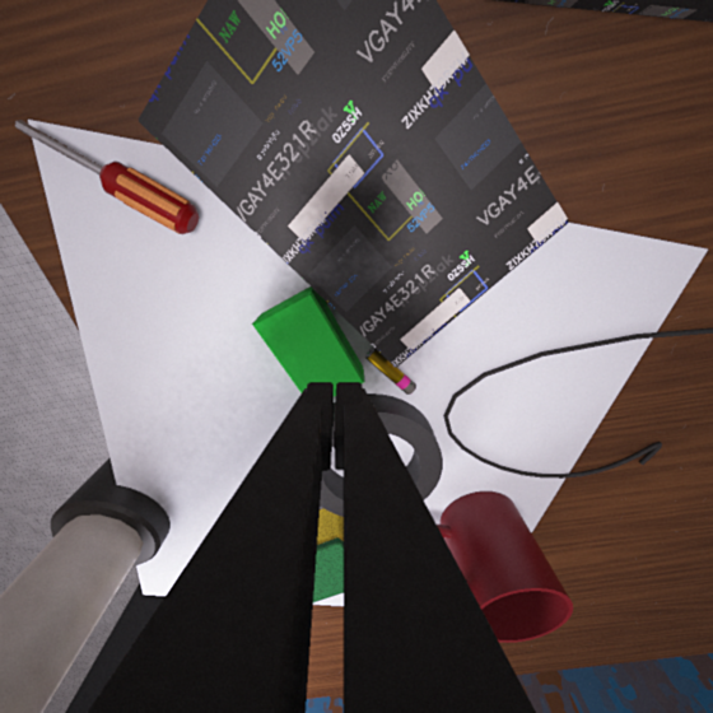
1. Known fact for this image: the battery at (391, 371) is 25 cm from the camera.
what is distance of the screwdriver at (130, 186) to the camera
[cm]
18
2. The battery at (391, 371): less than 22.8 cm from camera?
no
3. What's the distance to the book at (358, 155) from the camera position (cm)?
17.4
